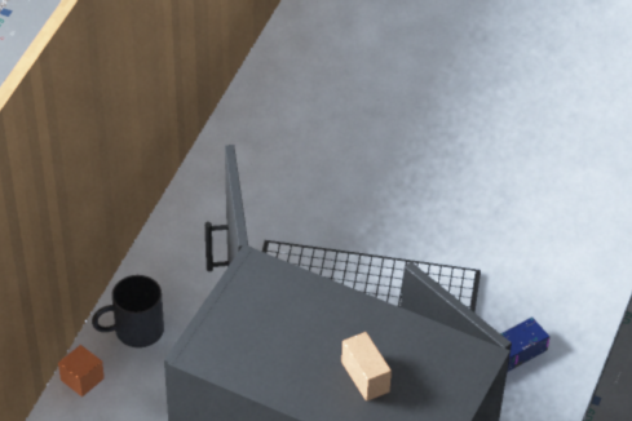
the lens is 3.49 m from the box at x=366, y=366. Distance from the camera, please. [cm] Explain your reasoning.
Depth = 349.0 cm (from the question)
So the depth is 349.0 cm.
